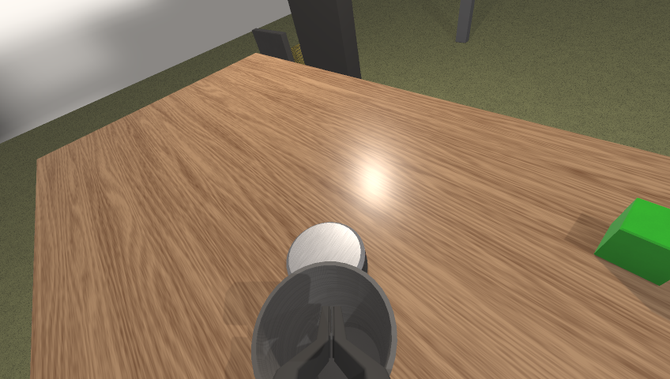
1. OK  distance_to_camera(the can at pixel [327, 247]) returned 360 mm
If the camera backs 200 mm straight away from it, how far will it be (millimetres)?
560 mm
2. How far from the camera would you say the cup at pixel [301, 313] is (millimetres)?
271 mm
